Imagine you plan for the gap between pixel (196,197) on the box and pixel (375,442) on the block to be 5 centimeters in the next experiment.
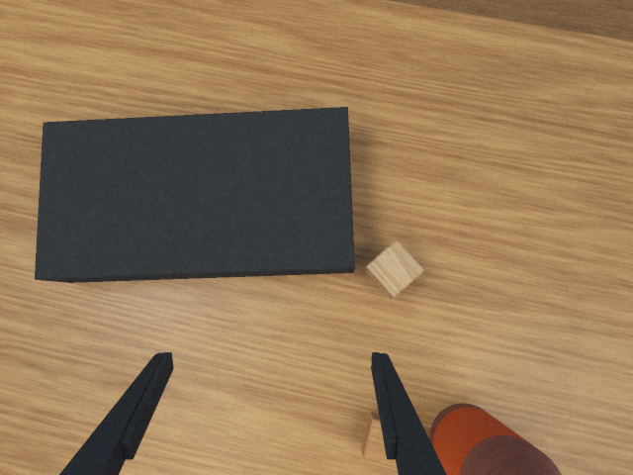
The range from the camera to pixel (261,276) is 36.6 centimeters.
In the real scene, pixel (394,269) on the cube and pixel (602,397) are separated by 17.6 centimeters, point to point.
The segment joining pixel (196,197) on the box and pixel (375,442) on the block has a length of 20.6 centimeters.
